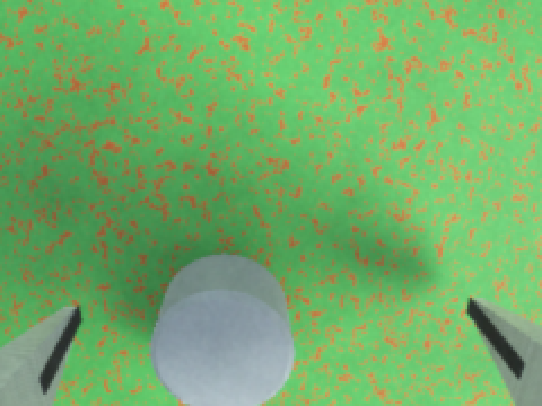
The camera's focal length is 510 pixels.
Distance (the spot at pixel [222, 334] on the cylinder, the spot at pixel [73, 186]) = 51 millimeters.
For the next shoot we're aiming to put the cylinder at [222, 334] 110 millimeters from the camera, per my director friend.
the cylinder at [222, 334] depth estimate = 103 millimeters.
